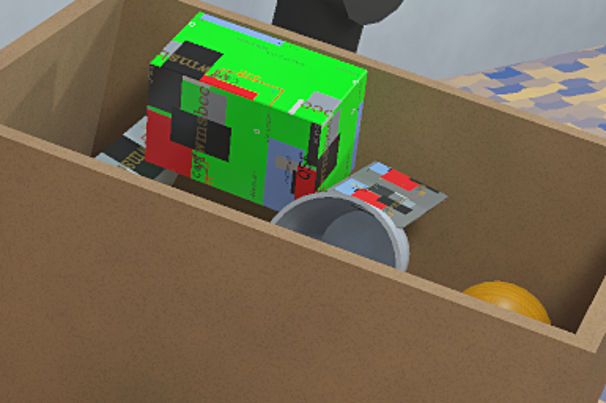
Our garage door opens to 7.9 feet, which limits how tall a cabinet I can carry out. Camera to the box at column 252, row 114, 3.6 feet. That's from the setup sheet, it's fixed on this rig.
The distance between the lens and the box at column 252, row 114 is 3.6 feet.
